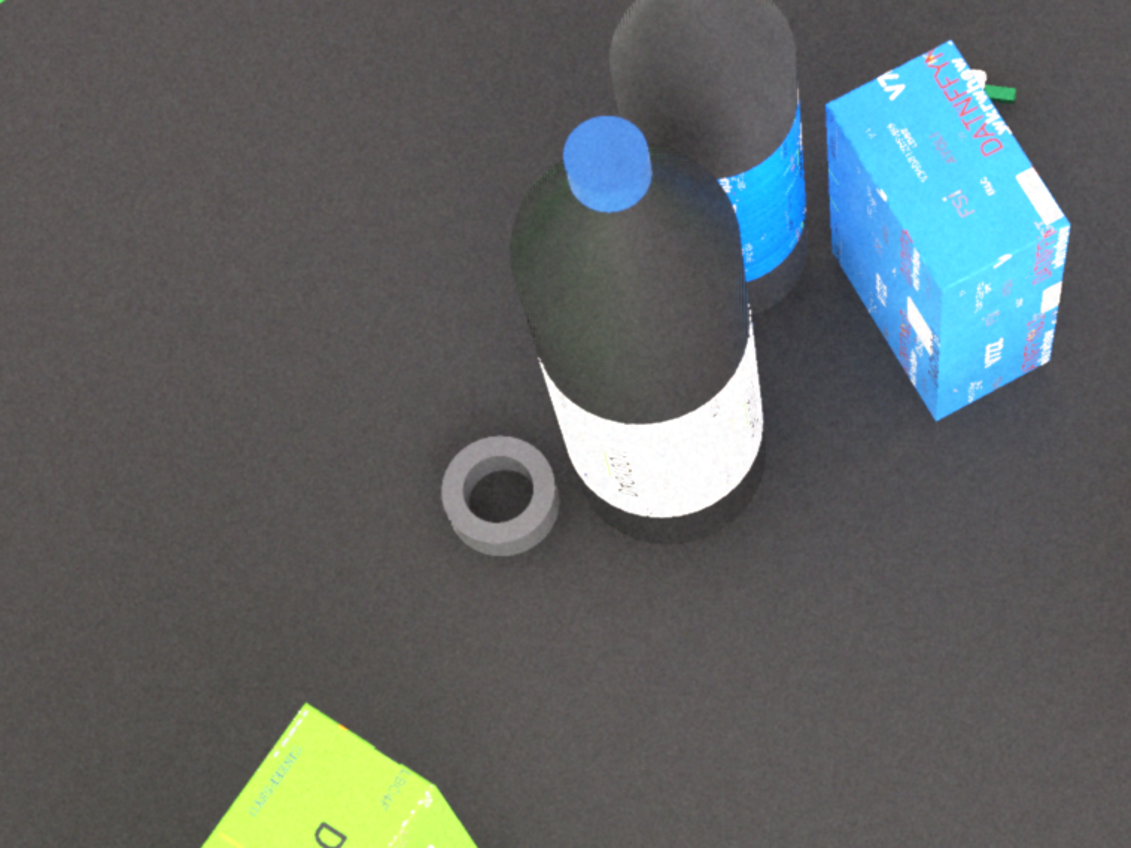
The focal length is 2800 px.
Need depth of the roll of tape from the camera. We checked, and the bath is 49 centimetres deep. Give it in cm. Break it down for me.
Physical size ≈ 5.0 cm
Opposite edges: (450, 521), (550, 471)
Size in the image = √((550 - 450)² + (521 - 471)²) = 112 px
Depth = focal length · physical size / size in the image = 2800 · 5.0 / 112 = 125.0 cm
